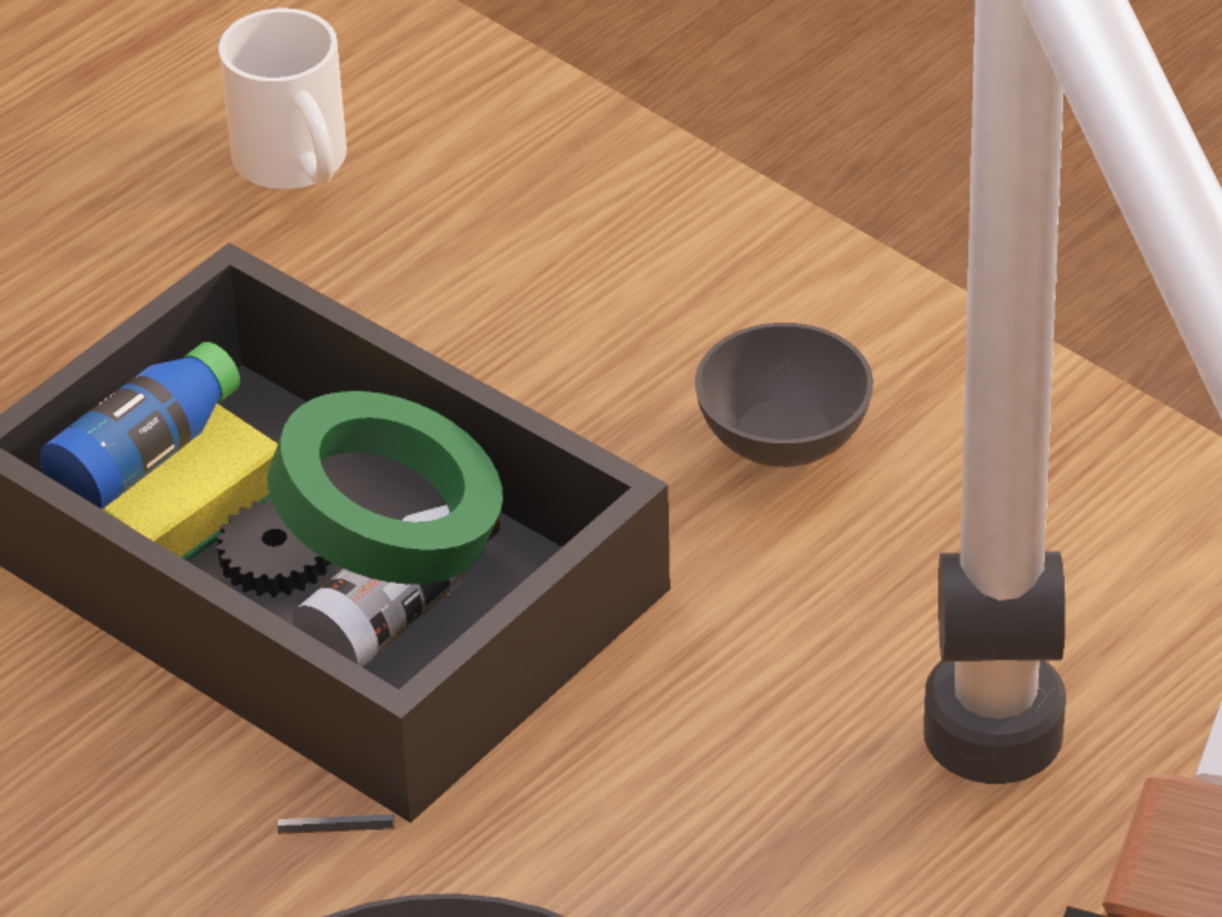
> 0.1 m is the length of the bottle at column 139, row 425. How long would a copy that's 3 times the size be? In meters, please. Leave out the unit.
0.3
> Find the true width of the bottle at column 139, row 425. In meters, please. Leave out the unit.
0.04
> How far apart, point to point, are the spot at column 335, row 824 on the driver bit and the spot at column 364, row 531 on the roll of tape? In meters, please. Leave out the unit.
0.13
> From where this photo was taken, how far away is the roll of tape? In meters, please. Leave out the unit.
1.73
